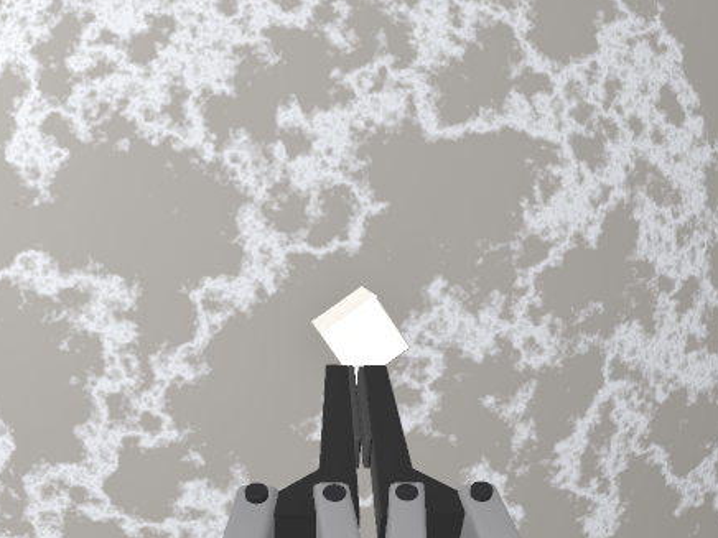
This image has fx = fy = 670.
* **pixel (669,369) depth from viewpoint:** 30.8 cm
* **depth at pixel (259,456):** 26.7 cm
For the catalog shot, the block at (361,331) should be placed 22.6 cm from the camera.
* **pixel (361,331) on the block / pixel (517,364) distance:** 8.4 cm
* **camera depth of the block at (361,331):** 24.5 cm
